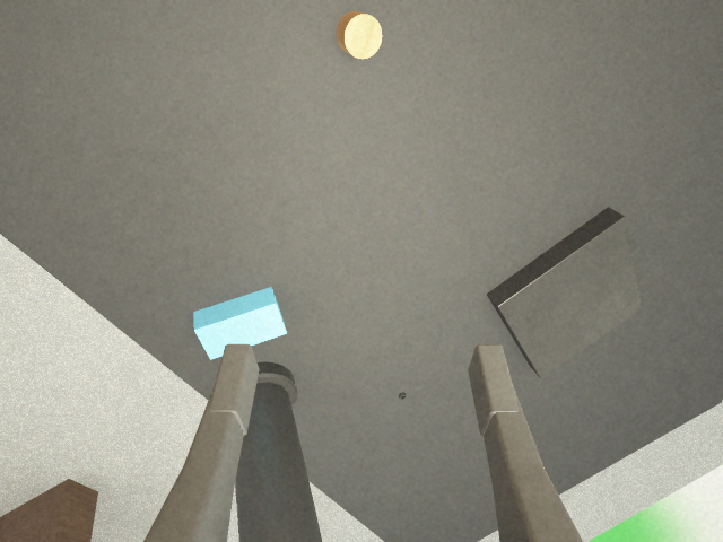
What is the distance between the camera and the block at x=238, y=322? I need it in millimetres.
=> 411 millimetres
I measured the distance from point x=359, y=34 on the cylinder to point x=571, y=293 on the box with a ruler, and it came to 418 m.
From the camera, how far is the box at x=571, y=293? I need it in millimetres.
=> 557 millimetres
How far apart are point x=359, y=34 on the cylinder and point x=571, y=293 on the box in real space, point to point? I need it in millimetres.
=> I think there's been a mix-up: it looks like 418 millimetres, not 418 m.
